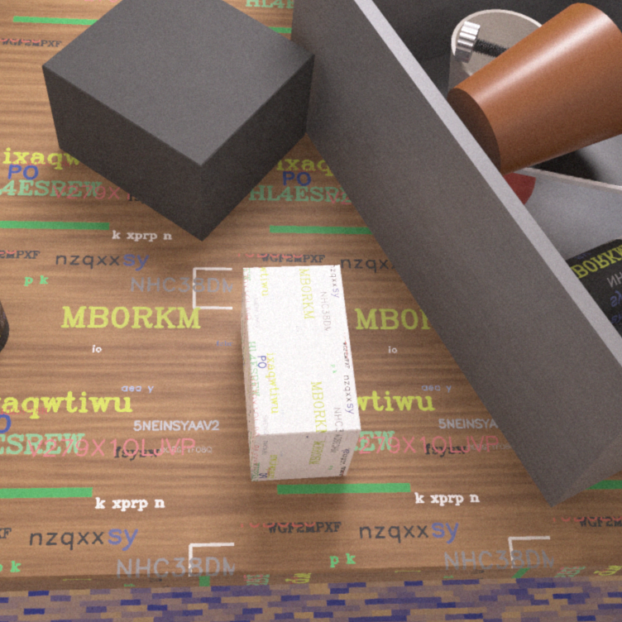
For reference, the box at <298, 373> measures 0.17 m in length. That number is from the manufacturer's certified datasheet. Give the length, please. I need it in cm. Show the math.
Real size = 17.0 cm (from the question)
Answer: 17.0 cm
